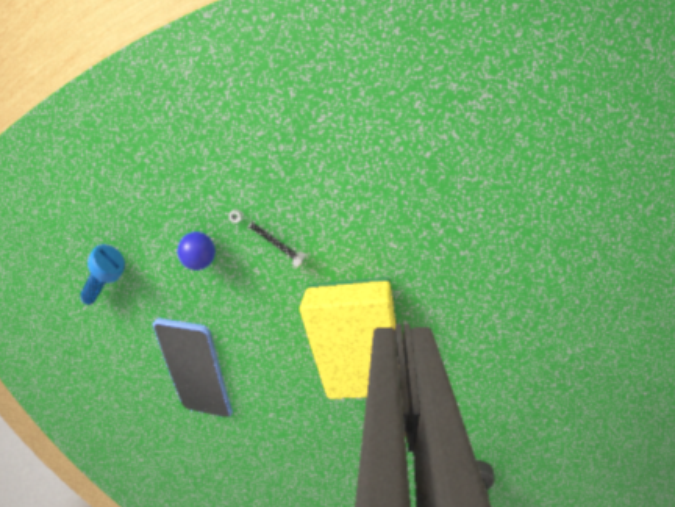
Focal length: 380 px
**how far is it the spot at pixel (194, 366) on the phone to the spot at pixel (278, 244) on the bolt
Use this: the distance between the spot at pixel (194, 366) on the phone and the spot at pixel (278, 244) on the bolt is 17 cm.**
17 cm

